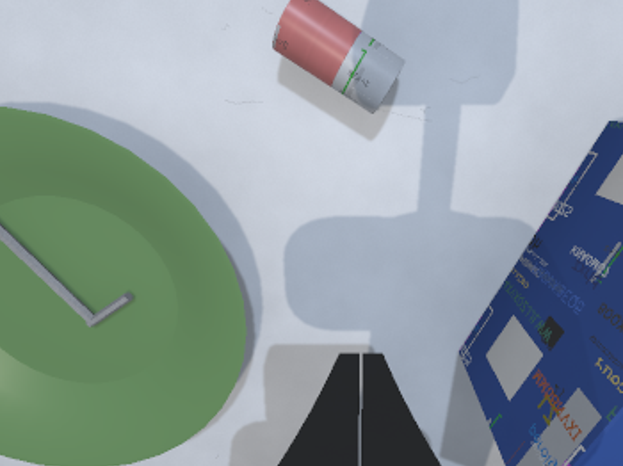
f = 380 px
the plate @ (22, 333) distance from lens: 236 mm
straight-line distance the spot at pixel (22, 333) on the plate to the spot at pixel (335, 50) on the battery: 228 mm
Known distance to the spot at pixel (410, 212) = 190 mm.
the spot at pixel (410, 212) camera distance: 190 mm
